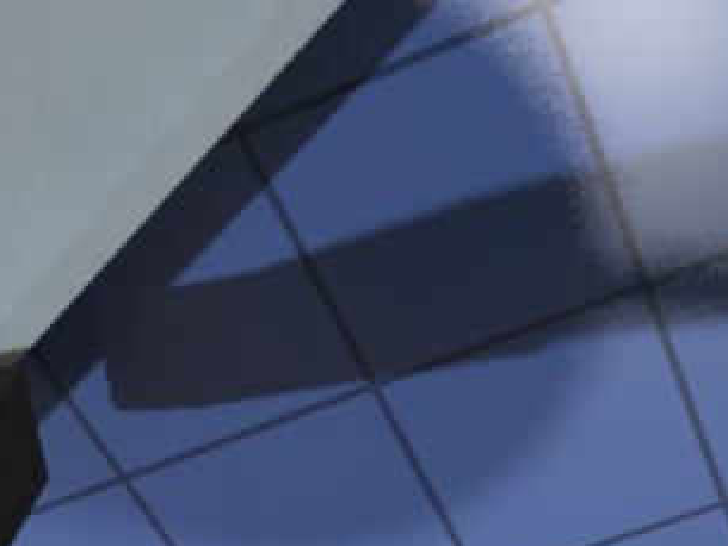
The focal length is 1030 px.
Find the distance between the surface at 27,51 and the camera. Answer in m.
0.12 meters
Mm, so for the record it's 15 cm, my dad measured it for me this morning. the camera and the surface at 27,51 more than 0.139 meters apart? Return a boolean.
true
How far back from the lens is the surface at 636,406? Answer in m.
0.175 meters
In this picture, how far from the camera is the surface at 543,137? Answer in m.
0.155 meters
